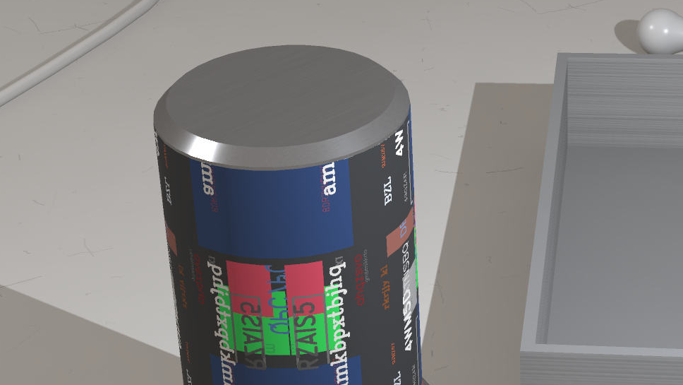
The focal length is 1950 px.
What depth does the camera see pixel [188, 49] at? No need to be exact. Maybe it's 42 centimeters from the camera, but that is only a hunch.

94 centimeters

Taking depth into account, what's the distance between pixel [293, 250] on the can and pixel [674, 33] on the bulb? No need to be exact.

39 centimeters

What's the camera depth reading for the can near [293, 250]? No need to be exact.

54 centimeters

